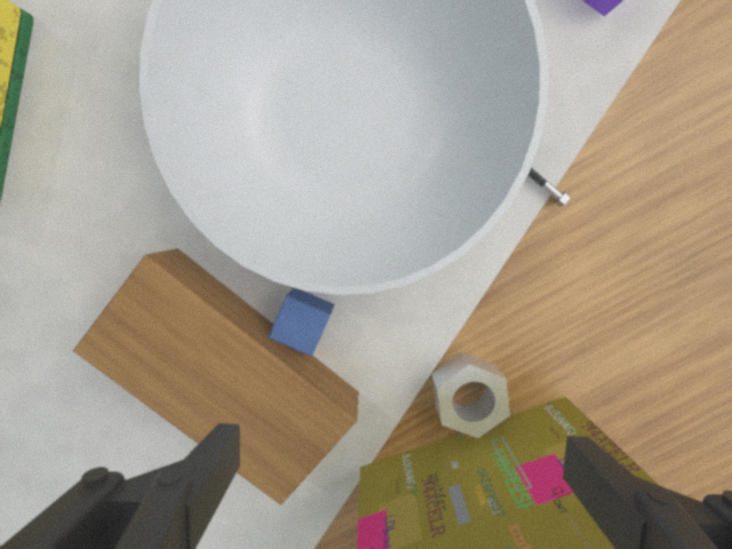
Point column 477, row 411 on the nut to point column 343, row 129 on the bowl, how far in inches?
5.8 inches.
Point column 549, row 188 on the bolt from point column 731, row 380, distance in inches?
5.4 inches.
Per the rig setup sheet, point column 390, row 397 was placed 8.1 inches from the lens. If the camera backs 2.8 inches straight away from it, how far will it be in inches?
10.9 inches.
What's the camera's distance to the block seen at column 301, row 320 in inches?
7 inches.
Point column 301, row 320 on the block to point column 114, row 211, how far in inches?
4.2 inches.
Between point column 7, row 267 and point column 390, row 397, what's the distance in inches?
7.9 inches.
